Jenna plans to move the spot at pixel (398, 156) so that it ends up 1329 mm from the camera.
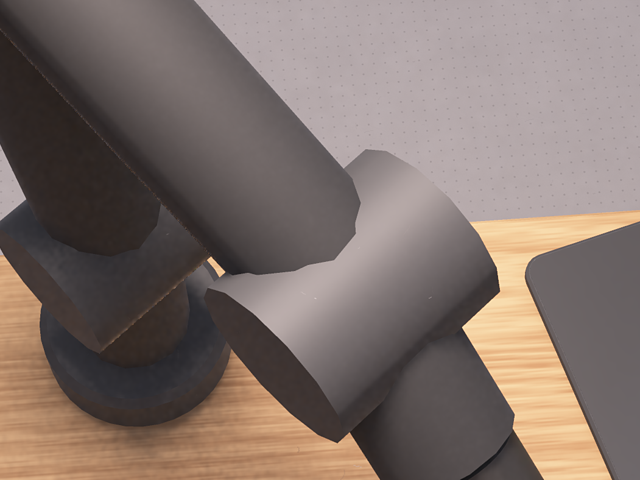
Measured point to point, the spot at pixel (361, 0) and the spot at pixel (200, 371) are 1055 mm apart.
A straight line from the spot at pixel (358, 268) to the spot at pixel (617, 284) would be 334 mm long.
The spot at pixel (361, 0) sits 1854 mm from the camera.
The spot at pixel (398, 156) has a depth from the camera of 1781 mm.
